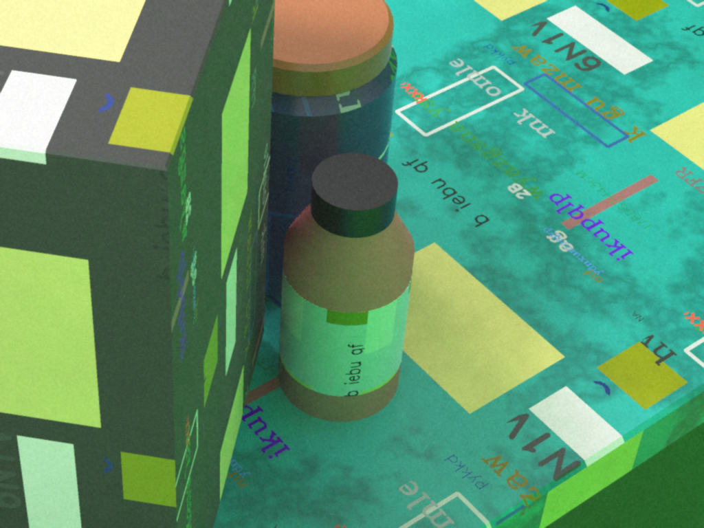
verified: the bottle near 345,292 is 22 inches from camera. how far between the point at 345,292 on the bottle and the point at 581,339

5.2 inches

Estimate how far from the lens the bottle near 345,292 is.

From what you told me, 22 inches.

